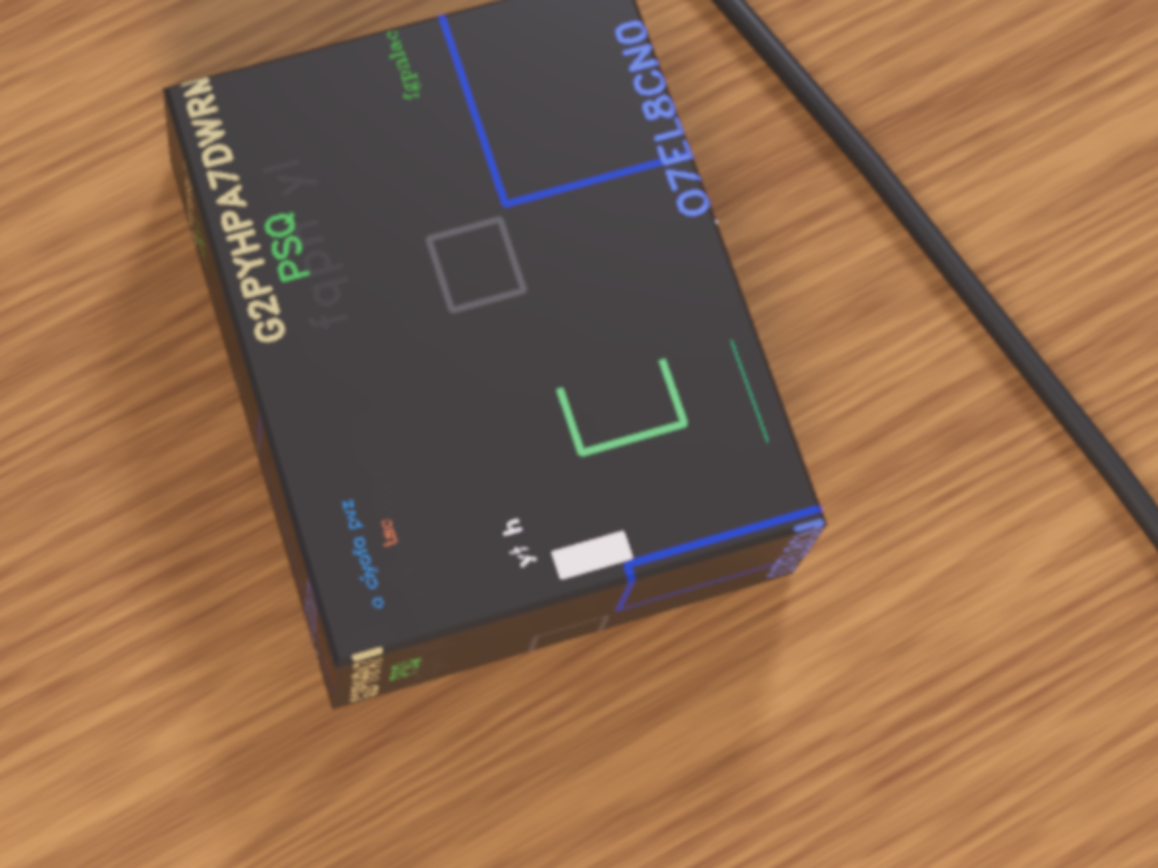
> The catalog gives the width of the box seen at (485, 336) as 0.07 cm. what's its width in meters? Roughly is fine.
Roughly 0.07 m. The 0.07 cm figure must have the wrong number or unit.
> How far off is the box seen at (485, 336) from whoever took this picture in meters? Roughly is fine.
Approximately 0.37 m.
